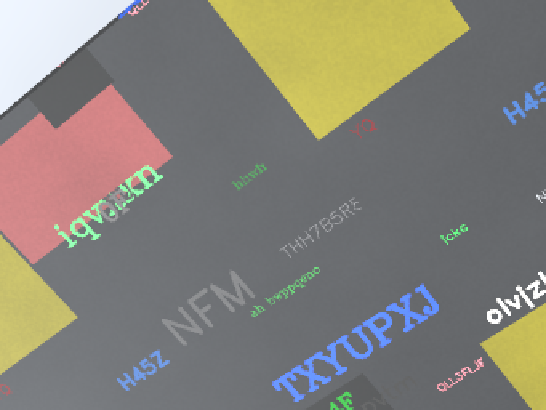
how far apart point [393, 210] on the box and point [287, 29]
4.3 centimetres
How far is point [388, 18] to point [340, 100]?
1.9 centimetres
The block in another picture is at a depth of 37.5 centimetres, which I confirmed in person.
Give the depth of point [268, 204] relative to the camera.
19.6 centimetres
